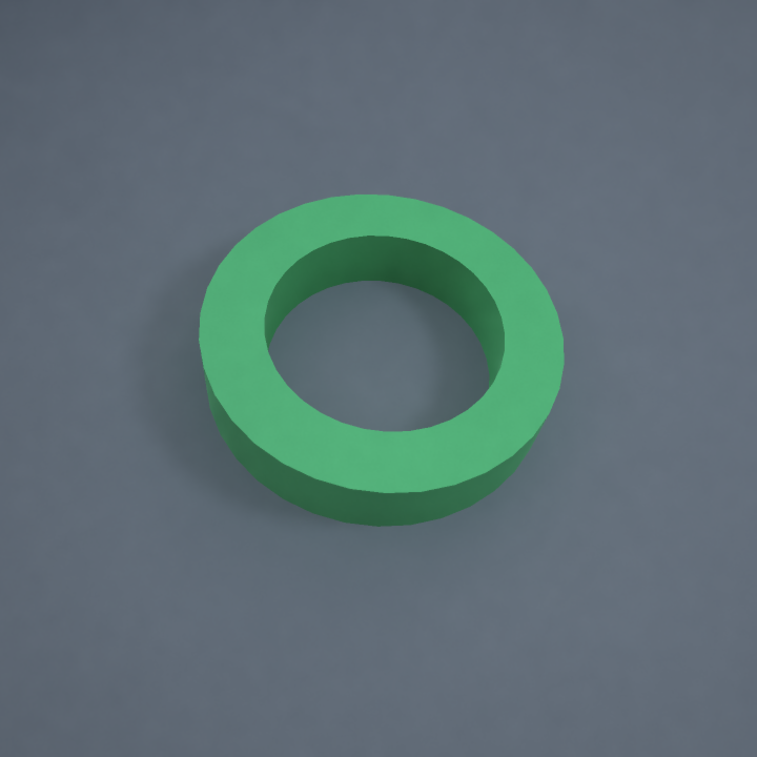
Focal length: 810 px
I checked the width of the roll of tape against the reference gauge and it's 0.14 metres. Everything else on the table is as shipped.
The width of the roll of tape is 0.14 metres.
